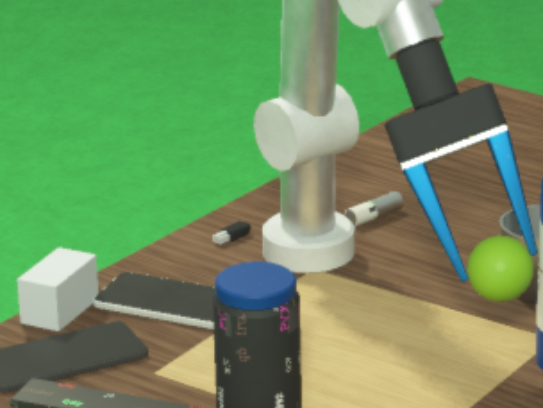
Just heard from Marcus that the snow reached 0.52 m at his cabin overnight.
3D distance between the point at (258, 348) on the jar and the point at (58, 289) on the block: 0.3 m
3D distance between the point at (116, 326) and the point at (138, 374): 0.09 m
